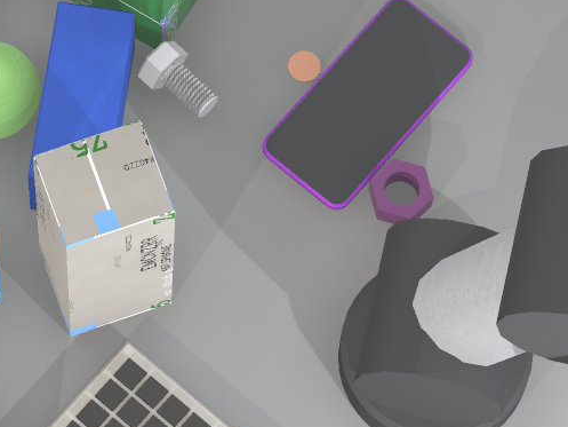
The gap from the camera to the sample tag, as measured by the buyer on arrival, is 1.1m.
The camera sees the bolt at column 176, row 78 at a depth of 2.46m.
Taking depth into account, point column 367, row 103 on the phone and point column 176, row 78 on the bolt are 0.13m apart.
